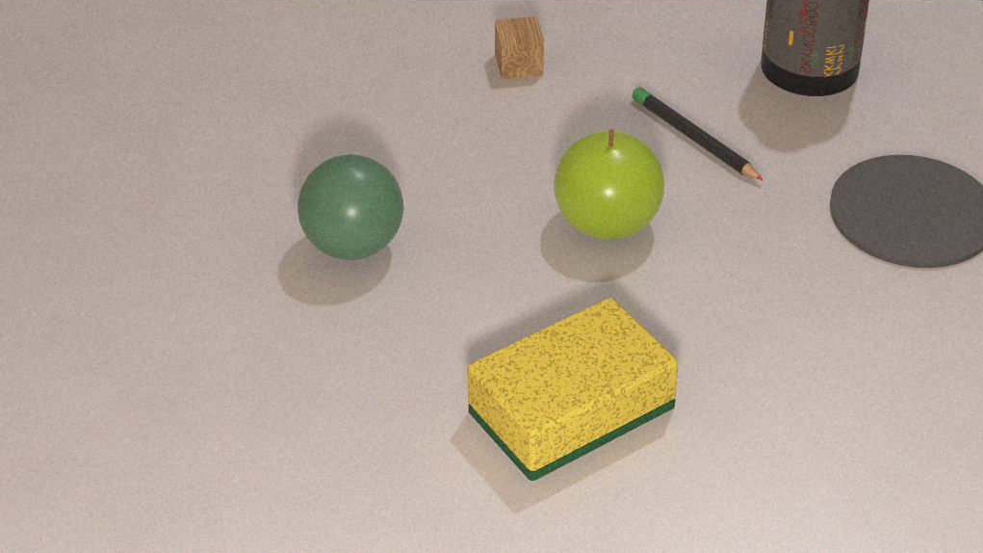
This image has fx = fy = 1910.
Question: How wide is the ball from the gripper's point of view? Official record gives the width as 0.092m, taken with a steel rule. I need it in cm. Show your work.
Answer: Actual size = 9.2 cm (your figure)
There's nothing to calculate: the width is 9.2 cm.
